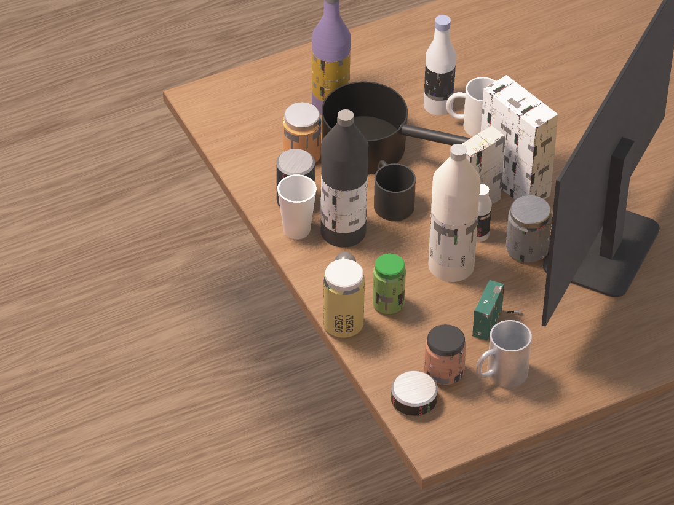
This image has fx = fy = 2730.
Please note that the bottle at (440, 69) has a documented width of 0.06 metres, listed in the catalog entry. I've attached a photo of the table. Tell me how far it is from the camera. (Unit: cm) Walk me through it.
True span ≈ 6.0 cm (as stated)
Opposite edges: (426, 64), (455, 65)
Span in the image = √((455 - 426)² + (65 - 64)²) = 29 px
Depth = focal length · true span / span in the image = 2730 · 6.0 / 29 = 564.8 cm
